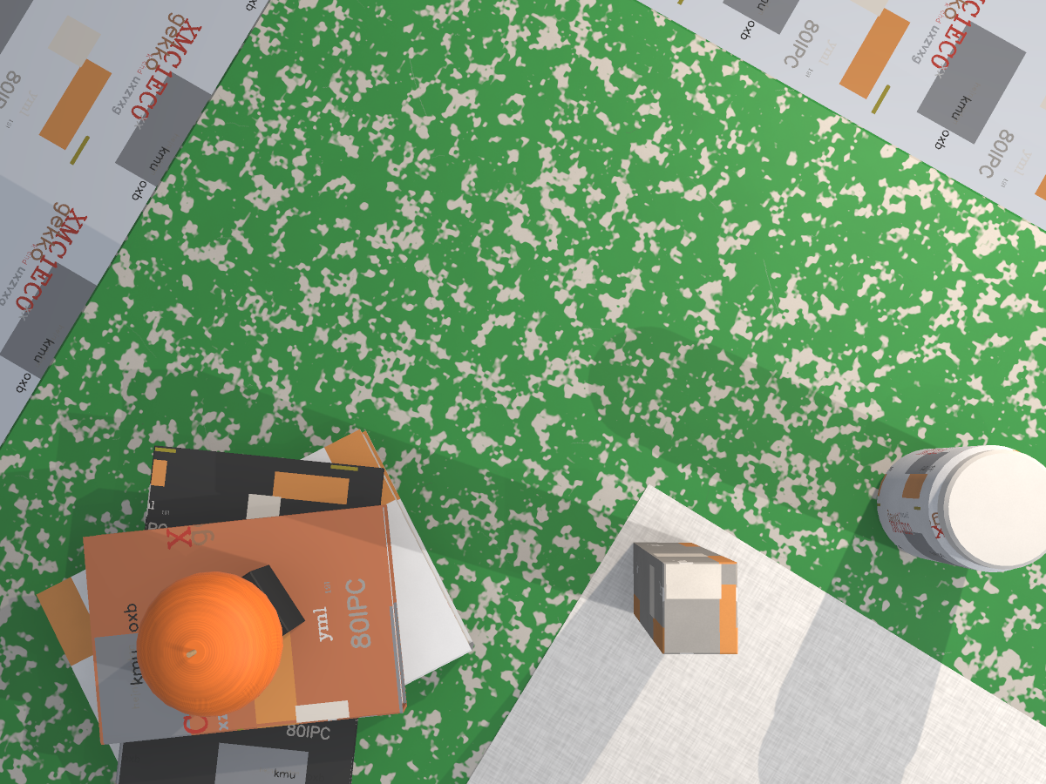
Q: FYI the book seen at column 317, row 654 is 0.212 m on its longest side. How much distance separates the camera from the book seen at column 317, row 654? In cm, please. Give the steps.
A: Real span ≈ 21.2 cm (from the question)
Edges: (91, 640), (396, 608)
Span in the image = √((396 − 91)² + (640 − 608)²) = 307 px
Focal length ≈ 1360 px
Depth = focal length × real span ÷ span in the image = 1360 × 21.2 ÷ 307 = 93.9 cm
